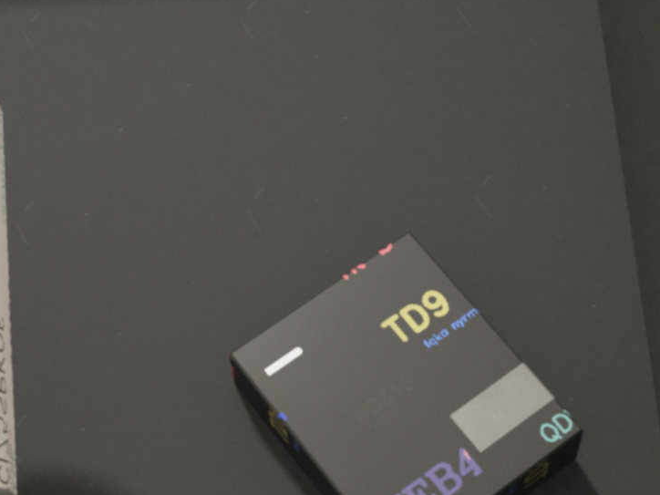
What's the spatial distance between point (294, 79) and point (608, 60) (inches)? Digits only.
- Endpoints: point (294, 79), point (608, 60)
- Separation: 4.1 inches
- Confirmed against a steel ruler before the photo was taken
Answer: 4.1
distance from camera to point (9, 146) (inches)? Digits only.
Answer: 22.6
